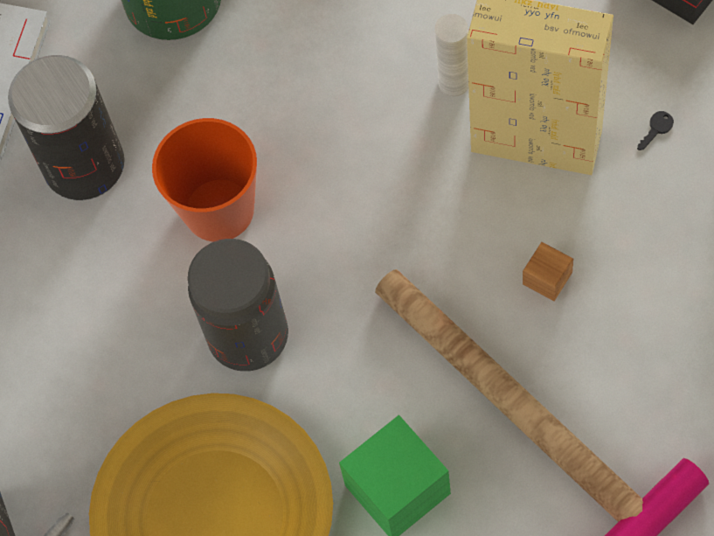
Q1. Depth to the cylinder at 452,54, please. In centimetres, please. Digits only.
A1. 146

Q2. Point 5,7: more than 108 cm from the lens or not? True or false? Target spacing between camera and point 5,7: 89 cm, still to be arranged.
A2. True

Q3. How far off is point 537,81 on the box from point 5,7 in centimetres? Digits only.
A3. 47

